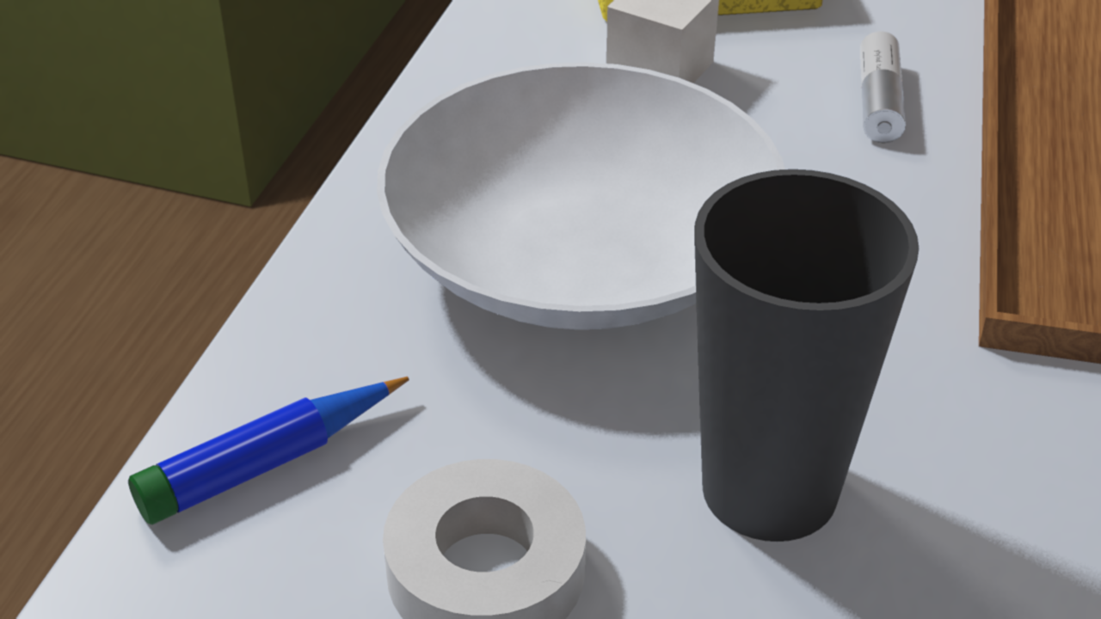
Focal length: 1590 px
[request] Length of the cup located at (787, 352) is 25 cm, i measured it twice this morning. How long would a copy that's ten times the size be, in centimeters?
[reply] 250 cm
